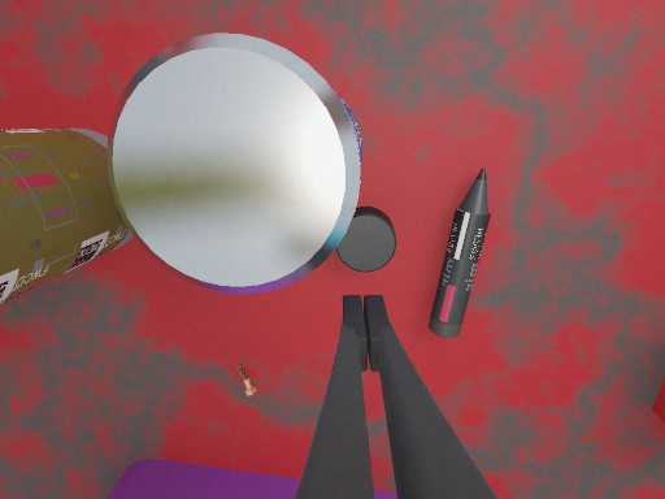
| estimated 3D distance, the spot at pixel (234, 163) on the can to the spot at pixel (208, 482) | 23.8 centimeters |
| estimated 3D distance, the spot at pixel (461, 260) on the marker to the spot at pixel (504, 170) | 5.1 centimeters |
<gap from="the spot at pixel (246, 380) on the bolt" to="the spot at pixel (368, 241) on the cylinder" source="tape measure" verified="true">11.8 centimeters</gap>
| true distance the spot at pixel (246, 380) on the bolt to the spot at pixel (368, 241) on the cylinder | 11.8 centimeters |
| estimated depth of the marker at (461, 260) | 21.8 centimeters |
